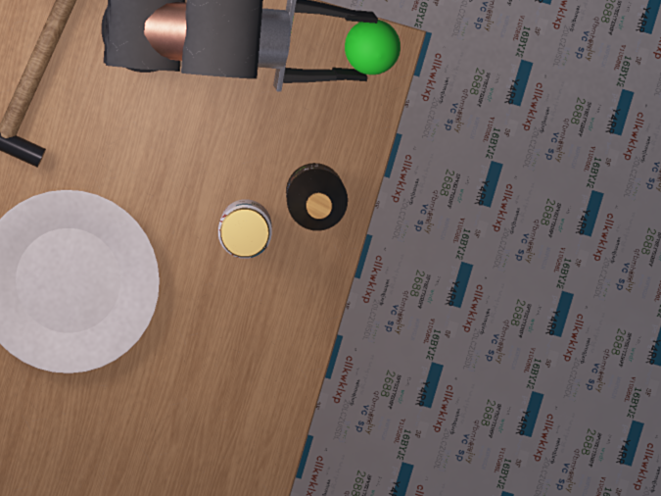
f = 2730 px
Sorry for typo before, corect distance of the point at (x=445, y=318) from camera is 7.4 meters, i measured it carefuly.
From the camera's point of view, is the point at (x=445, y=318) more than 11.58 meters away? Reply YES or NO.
NO
